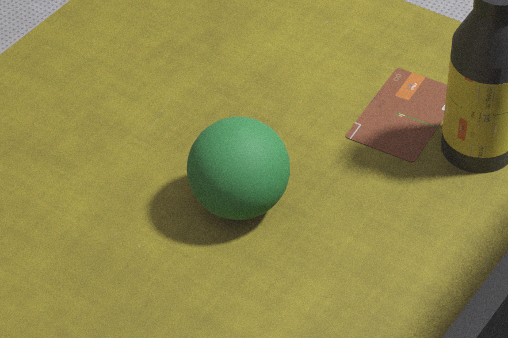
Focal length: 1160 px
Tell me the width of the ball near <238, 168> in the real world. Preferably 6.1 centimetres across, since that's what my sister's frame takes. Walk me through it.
Depth ≈ 73.5 cm
Edges: (187, 168), (289, 168)
Size in the image = 289 - 187 = 102 px
Physical size = depth · size in the image / focal length = 73.5 · 102 / 1160 = 6.5 cm
